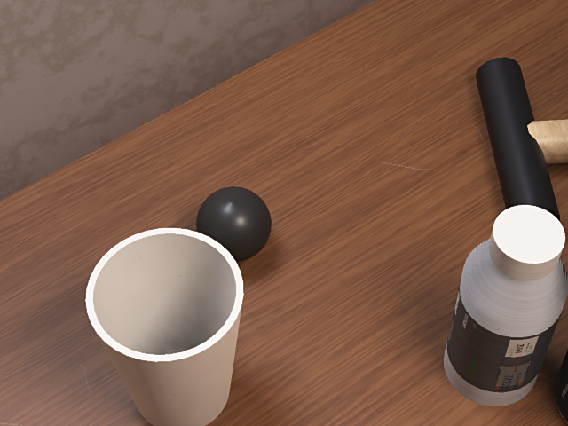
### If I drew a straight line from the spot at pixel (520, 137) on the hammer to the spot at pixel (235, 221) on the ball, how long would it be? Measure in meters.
Roughly 0.168 meters.

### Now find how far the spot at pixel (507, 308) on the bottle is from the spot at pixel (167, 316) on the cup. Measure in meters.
Roughly 0.165 meters in a straight line.

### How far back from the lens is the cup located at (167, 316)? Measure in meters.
Maybe 0.536 meters.

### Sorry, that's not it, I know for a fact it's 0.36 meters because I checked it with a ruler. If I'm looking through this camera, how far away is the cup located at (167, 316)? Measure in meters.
Using the given value, 0.36 meters.

